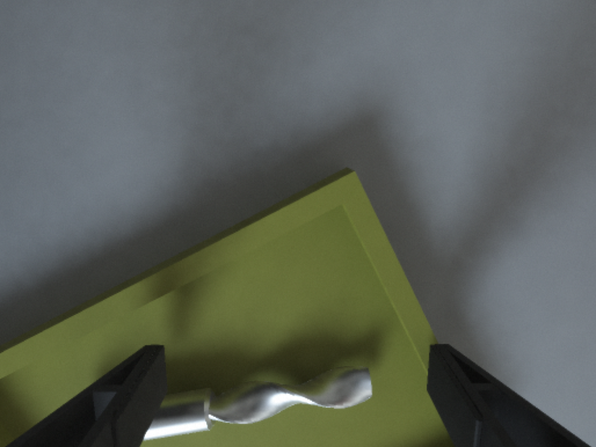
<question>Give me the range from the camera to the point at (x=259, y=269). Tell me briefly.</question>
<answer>Approximately 10.9 cm.</answer>
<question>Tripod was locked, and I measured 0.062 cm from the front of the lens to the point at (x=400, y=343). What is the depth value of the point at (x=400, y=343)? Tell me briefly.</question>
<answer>Roughly 11.6 cm. The 0.062 cm figure must have the wrong number or unit.</answer>
